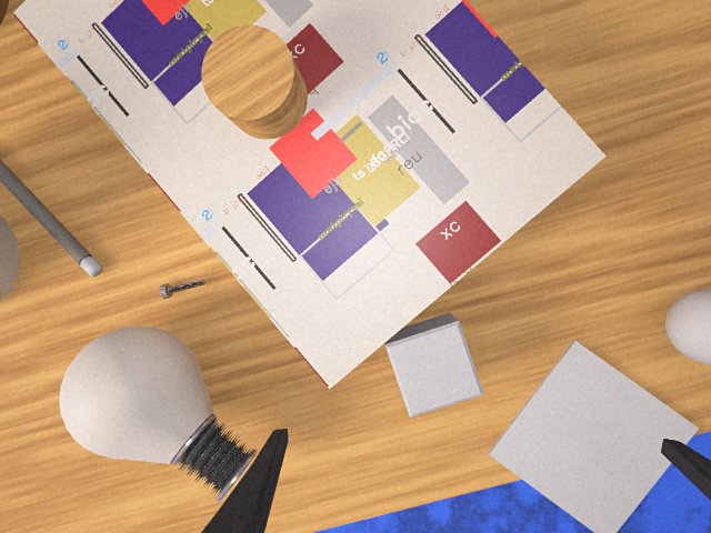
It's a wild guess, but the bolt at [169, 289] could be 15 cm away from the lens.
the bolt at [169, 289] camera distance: 22 cm
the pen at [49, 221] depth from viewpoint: 22 cm
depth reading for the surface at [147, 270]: 22 cm
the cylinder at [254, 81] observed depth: 16 cm
